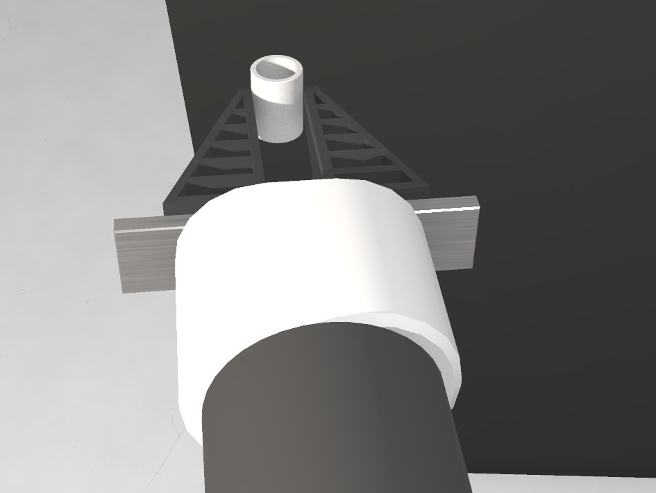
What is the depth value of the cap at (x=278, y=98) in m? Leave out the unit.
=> 0.376
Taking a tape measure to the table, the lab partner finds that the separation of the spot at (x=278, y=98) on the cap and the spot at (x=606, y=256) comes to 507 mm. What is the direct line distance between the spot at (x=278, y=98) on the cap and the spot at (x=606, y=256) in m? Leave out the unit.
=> 0.507
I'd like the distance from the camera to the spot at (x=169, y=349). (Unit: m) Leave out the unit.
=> 1.253
